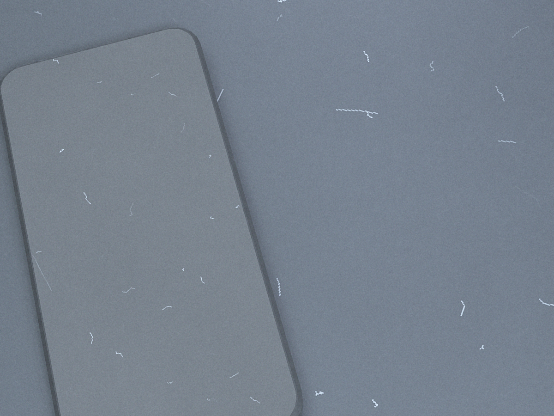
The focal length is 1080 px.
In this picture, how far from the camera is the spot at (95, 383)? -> 0.344 m
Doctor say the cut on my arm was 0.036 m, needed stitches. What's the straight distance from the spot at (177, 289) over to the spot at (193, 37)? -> 0.101 m
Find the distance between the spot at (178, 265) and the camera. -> 0.36 m
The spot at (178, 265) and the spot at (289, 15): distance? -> 0.113 m
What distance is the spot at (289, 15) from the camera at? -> 0.412 m
